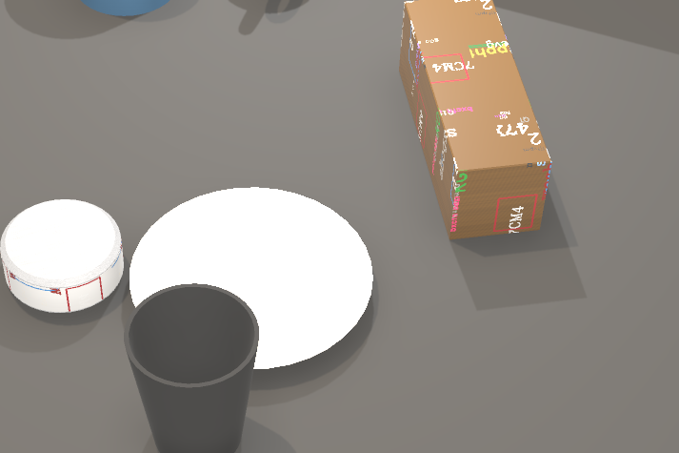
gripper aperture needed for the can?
8.3 centimetres
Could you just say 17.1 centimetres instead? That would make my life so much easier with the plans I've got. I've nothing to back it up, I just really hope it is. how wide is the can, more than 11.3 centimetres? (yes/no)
no
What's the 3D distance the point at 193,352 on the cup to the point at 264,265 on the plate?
13.1 centimetres
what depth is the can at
115.1 centimetres
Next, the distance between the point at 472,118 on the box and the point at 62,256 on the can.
31.2 centimetres
